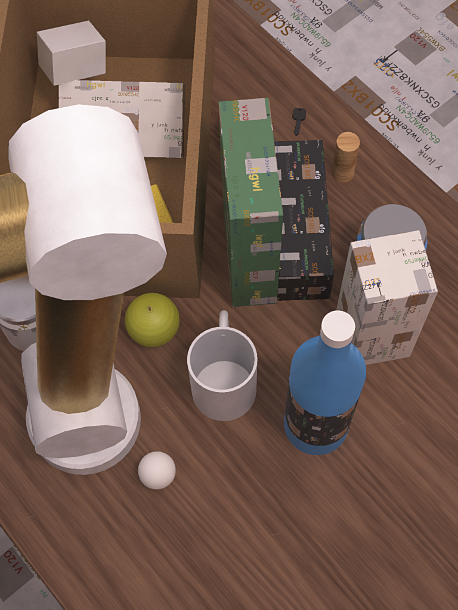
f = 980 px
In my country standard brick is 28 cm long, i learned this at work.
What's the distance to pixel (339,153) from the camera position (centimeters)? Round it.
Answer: Roughly 123 cm.
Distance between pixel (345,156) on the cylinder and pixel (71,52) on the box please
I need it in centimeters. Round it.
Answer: About 37 cm apart.
